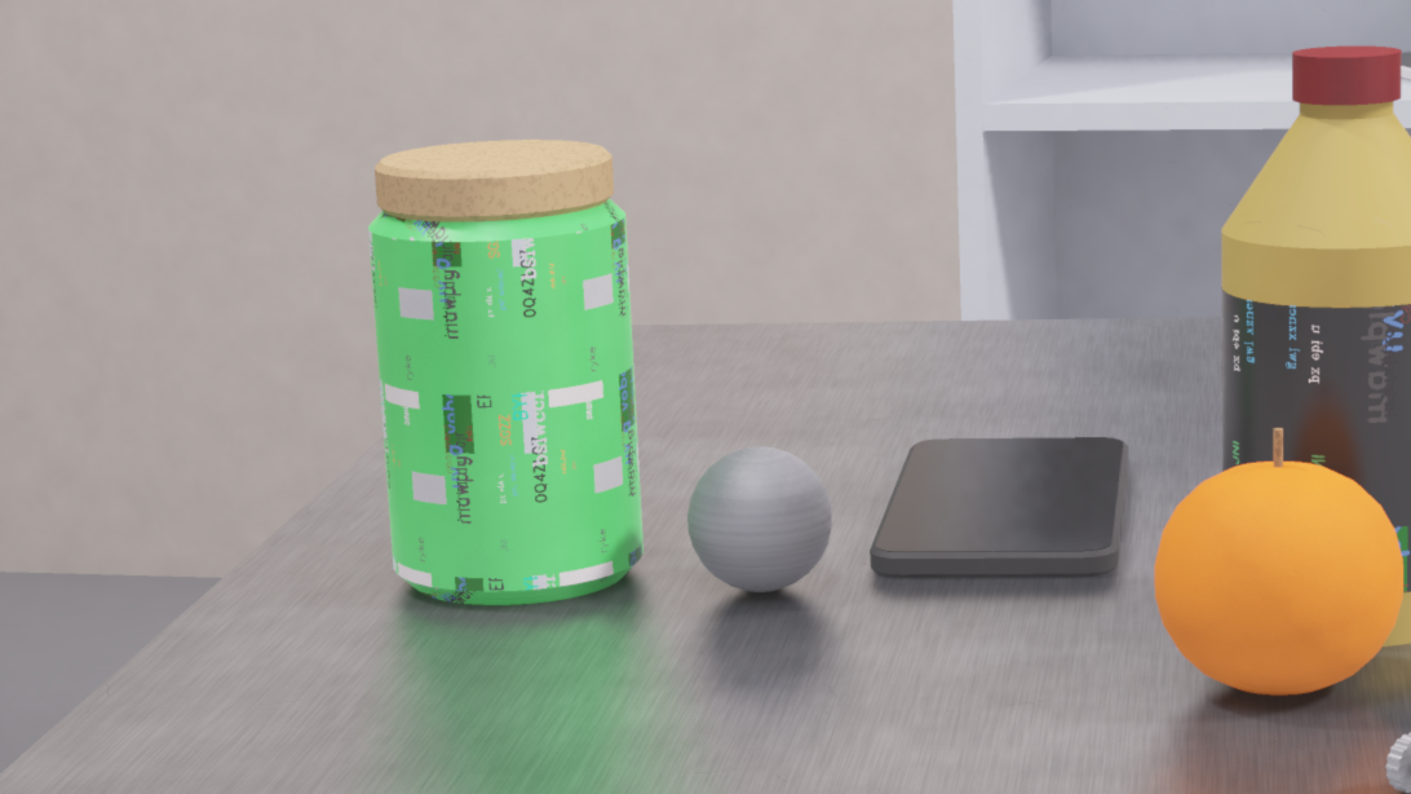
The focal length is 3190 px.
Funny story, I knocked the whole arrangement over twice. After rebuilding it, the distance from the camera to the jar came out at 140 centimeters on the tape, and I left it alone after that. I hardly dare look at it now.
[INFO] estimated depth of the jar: 140 centimeters.
